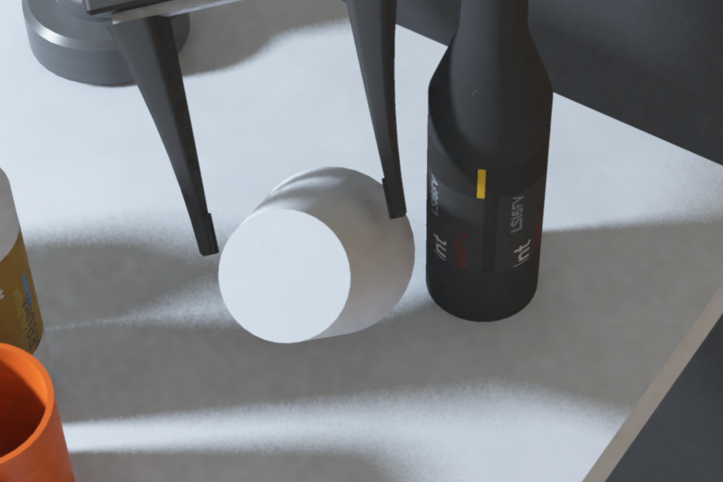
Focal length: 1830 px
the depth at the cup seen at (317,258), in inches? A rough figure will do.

32 inches

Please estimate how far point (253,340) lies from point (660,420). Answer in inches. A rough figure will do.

28 inches

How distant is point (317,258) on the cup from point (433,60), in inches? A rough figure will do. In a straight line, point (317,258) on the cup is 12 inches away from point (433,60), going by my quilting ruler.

12 inches

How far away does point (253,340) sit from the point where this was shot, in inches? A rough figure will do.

37 inches

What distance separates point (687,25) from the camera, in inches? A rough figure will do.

49 inches

